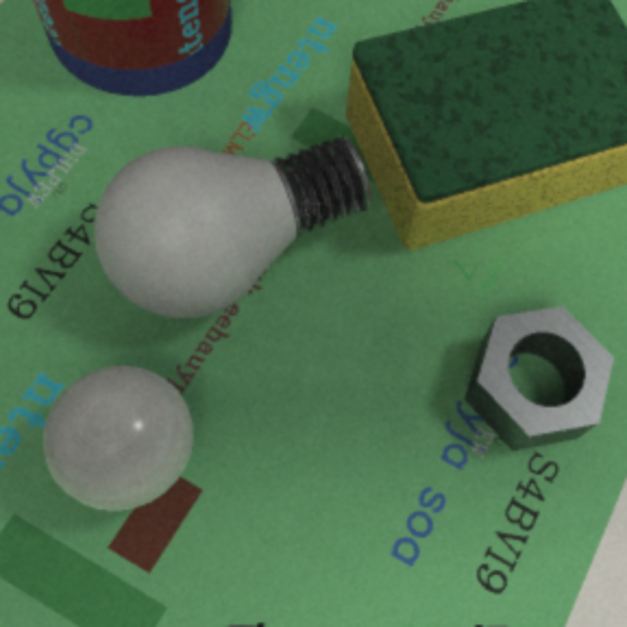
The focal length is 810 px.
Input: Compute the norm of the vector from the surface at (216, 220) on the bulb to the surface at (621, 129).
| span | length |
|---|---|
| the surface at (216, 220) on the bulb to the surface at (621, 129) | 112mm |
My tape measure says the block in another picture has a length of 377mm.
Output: 112mm
